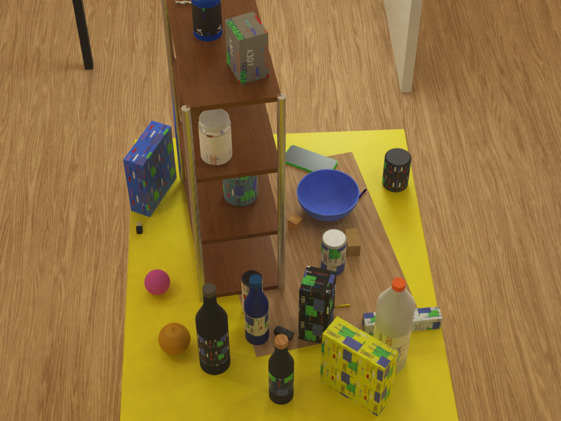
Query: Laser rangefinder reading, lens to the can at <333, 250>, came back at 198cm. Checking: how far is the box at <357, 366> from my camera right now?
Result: 177cm
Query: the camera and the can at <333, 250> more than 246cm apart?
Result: nope
